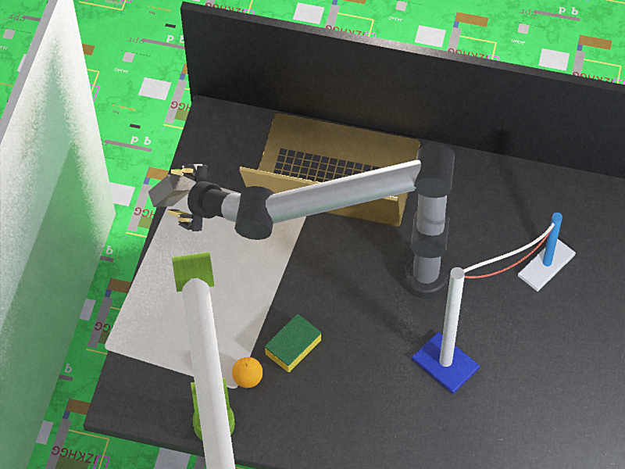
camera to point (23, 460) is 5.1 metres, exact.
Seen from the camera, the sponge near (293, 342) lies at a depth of 4.4 metres.
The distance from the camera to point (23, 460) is 5.1 metres.
